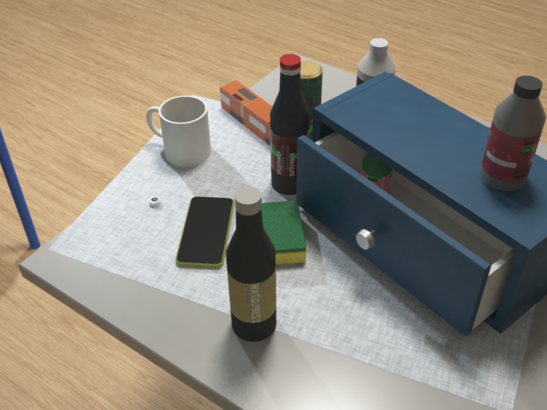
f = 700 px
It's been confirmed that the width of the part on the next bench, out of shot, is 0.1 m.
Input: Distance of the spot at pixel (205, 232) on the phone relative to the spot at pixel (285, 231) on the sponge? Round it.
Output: around 0.12 m
